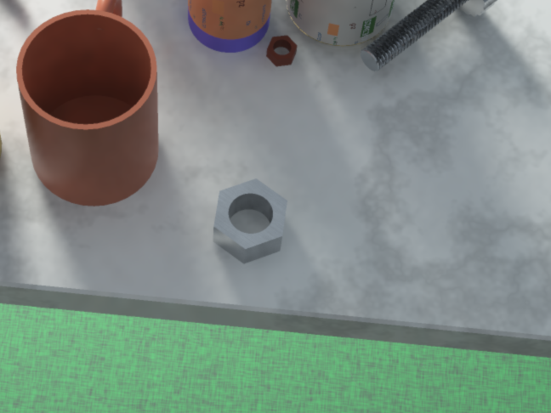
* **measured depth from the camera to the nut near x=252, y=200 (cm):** 86
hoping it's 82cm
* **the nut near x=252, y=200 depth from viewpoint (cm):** 86
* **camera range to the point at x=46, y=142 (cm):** 81
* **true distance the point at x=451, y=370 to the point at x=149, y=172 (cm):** 95
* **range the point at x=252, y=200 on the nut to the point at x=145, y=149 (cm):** 7
